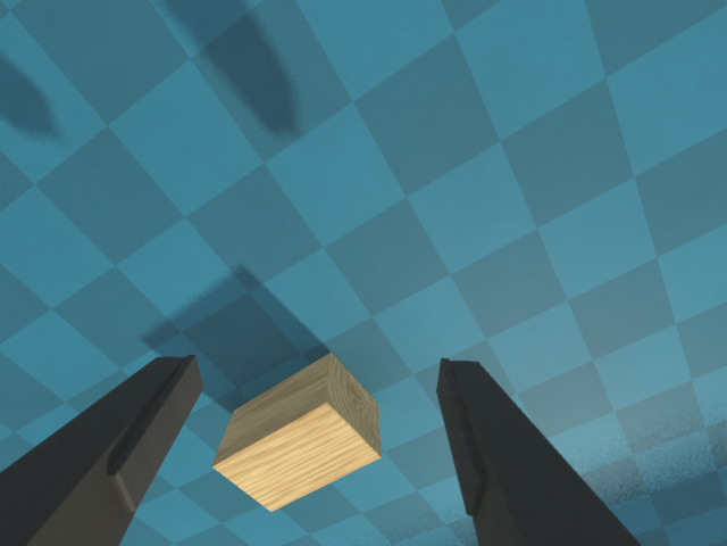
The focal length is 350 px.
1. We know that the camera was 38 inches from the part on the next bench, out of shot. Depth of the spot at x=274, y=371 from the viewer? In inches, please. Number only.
5.3
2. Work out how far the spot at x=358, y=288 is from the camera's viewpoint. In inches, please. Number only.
4.8
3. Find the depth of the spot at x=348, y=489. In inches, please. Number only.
6.5
